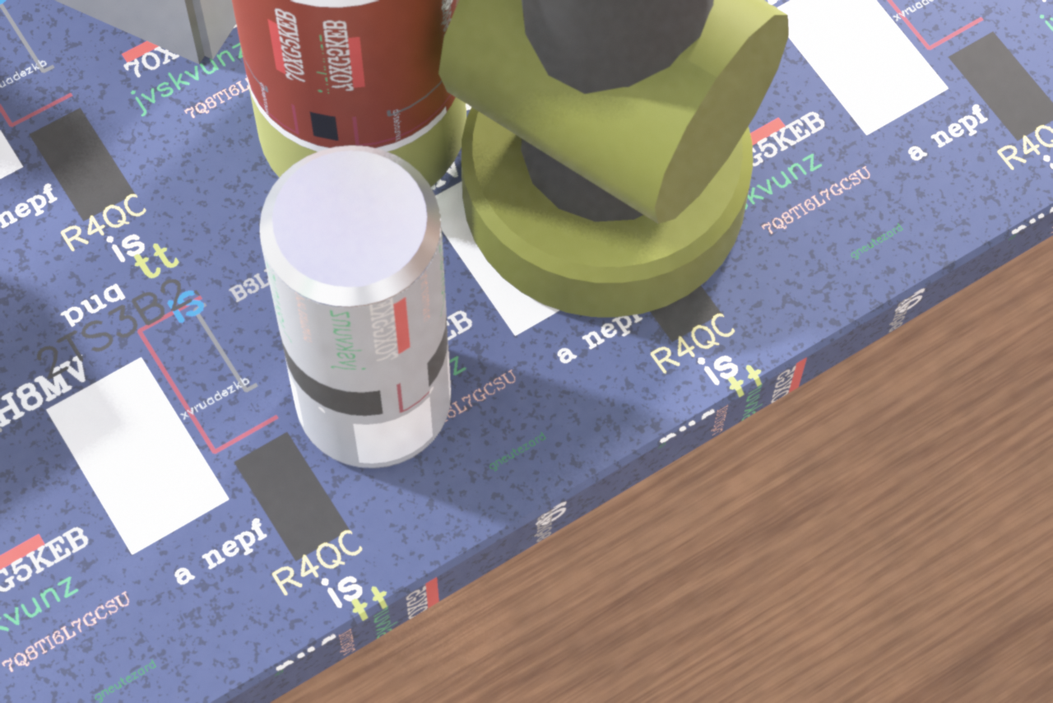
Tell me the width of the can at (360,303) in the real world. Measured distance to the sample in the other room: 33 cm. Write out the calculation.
Depth ≈ 69.9 cm
Edges: (276, 315), (445, 298)
Apparent size = √((445 − 276)² + (315 − 298)²) = 170 px
Focal length ≈ 2310 px
Real size = depth × apparent size / focal length = 69.9 × 170 / 2310 = 5.1 cm
